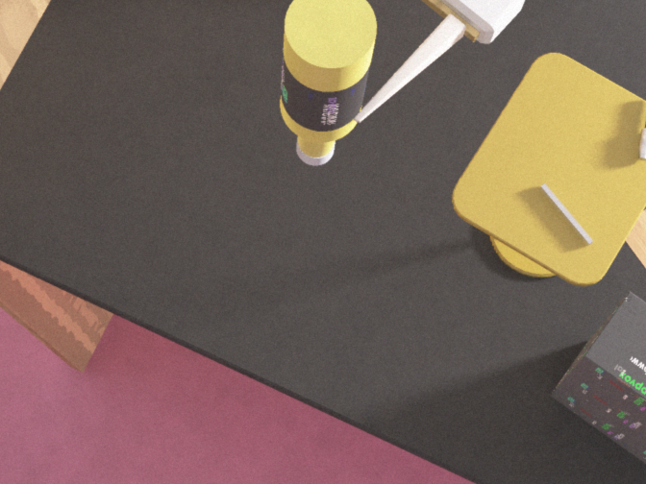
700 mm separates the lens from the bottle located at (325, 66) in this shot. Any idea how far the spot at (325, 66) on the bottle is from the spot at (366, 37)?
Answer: 25 mm
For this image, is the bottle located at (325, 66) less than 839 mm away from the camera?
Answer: yes
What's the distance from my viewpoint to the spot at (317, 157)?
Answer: 854 mm
